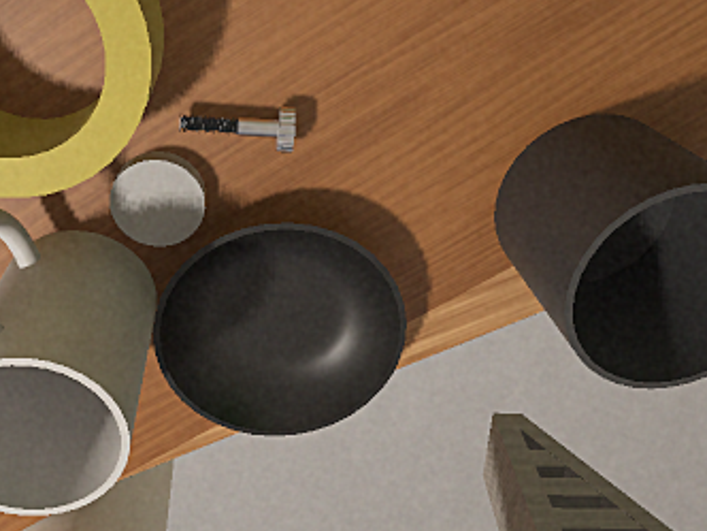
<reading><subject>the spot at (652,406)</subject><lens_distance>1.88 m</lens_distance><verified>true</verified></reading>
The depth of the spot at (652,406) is 1.88 m.
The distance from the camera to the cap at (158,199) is 0.396 m.
